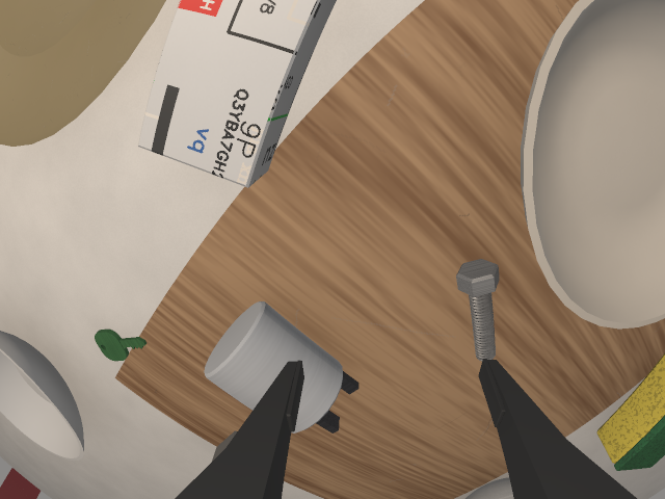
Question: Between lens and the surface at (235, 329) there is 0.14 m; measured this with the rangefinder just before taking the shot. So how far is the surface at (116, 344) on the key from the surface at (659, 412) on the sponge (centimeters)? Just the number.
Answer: 31.9

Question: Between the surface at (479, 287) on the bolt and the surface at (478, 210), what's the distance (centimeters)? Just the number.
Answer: 2.9

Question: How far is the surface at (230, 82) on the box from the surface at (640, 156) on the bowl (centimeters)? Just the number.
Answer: 15.4

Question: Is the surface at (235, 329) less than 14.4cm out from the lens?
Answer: Yes

